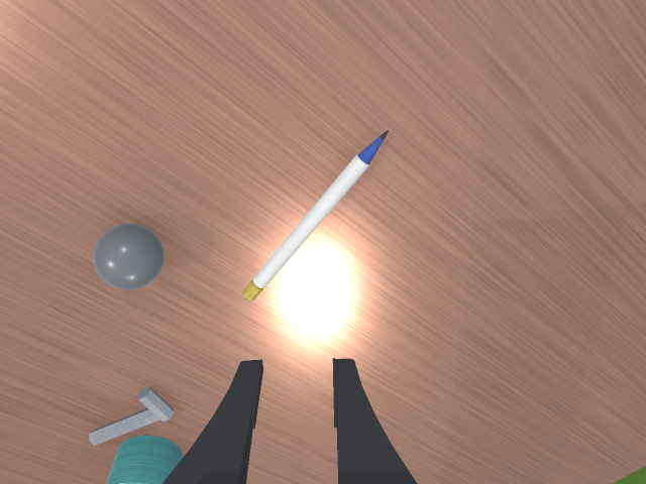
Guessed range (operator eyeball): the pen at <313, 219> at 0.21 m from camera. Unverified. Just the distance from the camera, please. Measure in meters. approximately 0.22 m
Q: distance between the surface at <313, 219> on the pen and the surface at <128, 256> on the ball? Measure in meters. approximately 0.08 m
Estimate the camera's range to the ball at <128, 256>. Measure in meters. approximately 0.2 m
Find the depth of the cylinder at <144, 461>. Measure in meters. approximately 0.29 m
